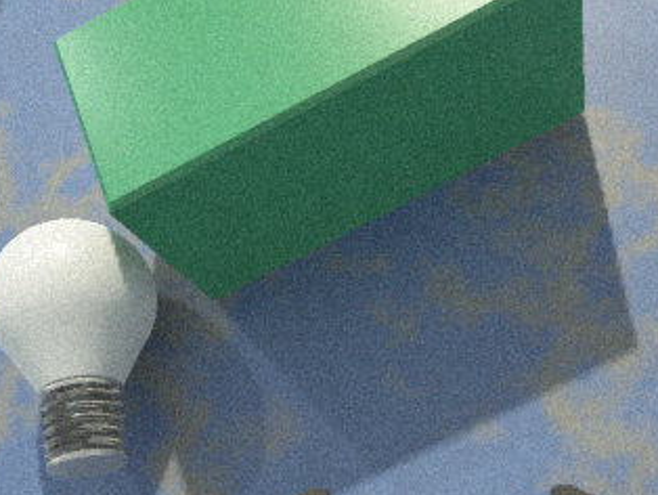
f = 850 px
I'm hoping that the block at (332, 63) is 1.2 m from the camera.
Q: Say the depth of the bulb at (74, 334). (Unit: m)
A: Roughly 0.175 m.
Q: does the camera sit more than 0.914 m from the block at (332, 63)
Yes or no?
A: No.
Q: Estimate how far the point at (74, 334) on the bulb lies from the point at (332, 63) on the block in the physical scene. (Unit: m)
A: Roughly 0.075 m.
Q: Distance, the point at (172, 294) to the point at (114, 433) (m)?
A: Roughly 0.042 m.
